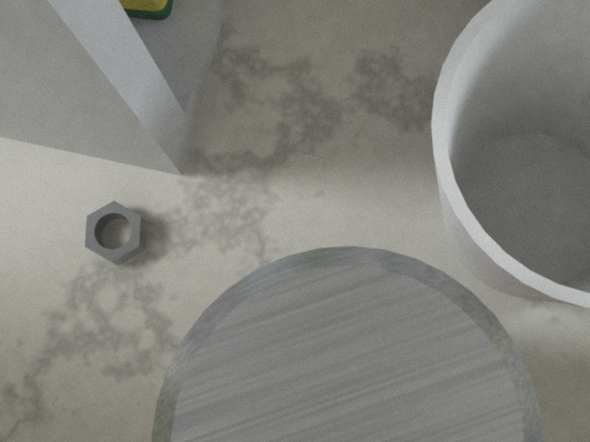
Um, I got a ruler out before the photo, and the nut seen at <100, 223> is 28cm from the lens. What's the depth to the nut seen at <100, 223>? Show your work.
Depth ≈ 28.0 cm (from the question)
There's nothing to calculate: the depth is 28.0 cm.
